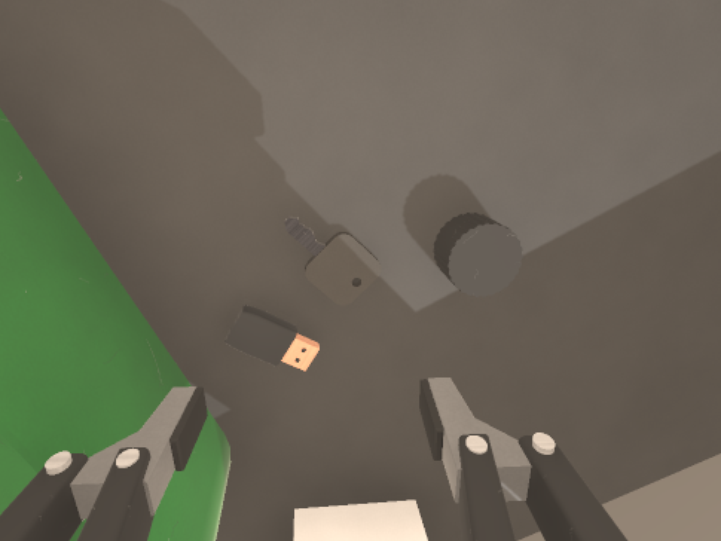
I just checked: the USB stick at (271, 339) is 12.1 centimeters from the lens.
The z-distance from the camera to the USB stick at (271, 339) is 12.1 centimeters.
